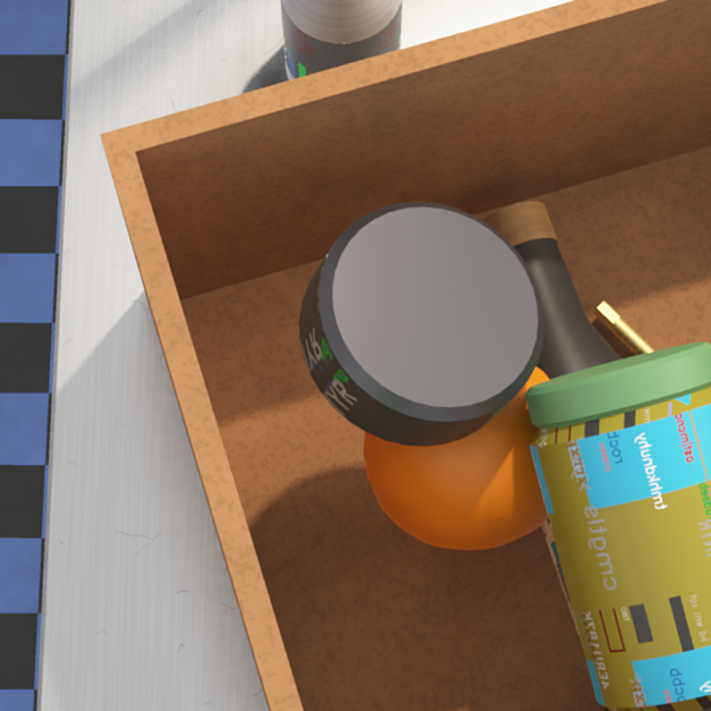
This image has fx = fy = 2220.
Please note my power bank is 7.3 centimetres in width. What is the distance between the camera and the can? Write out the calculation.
True span ≈ 8.8 cm
Endpoints: (335, 408), (505, 238)
Span in the image = √((505 − 335)² + (408 − 238)²) = 240 px
Distance from the camera = focal length × true span ÷ span in the image = 2220 × 8.8 ÷ 240 = 81.4 cm
